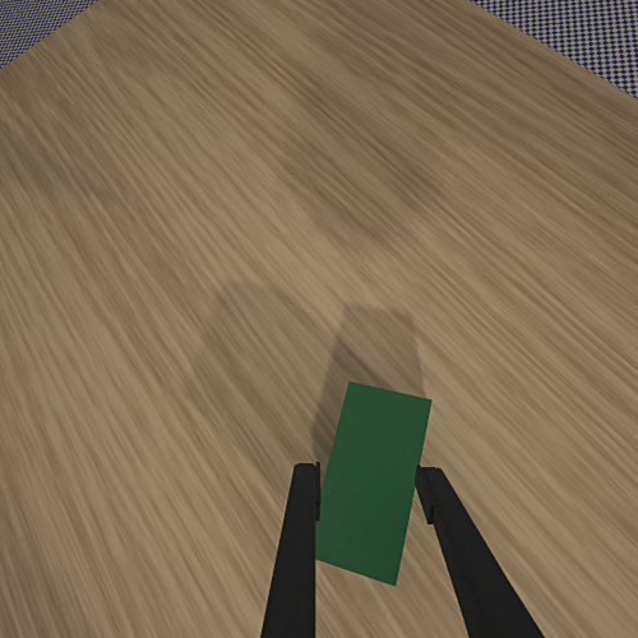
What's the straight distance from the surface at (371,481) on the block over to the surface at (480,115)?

28.5 cm

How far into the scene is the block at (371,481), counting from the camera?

21.3 cm

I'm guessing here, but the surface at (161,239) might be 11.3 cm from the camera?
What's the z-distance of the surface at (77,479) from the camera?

30.6 cm

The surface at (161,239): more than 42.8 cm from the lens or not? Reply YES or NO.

NO

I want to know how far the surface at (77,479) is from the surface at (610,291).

36.7 cm

